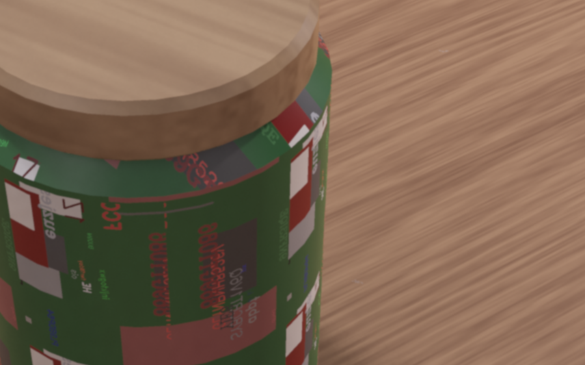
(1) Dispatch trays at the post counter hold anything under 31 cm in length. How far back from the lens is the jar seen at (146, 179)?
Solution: 28 cm or so.
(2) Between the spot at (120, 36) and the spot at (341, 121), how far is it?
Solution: They're about 18.3 cm apart.
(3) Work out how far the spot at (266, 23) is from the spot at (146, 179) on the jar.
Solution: About 4 cm apart.
